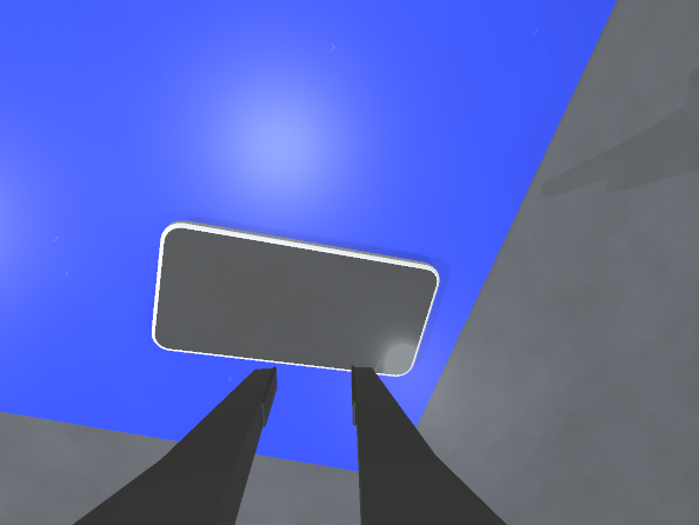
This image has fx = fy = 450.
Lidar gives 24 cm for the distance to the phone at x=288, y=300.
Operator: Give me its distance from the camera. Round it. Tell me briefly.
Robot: According to the information above, 24 cm.
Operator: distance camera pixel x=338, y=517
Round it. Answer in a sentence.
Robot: That's 31 cm.
